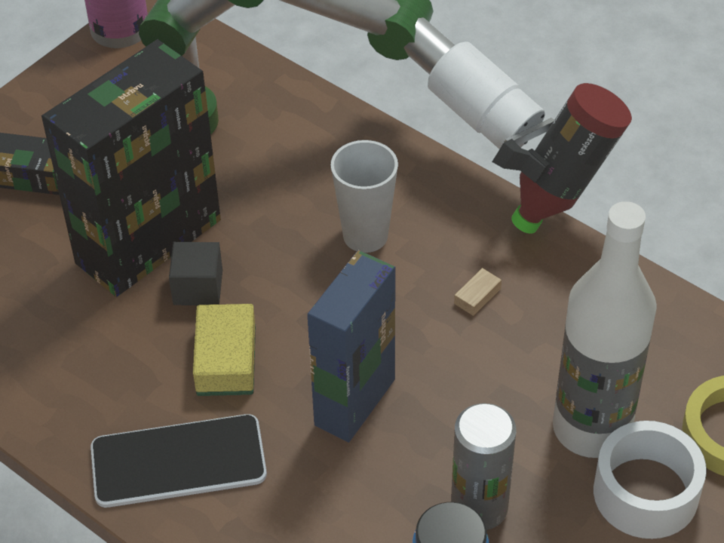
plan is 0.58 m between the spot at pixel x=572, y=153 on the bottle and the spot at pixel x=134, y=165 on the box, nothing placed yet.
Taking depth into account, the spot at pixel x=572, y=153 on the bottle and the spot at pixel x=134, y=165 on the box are 0.43 m apart.
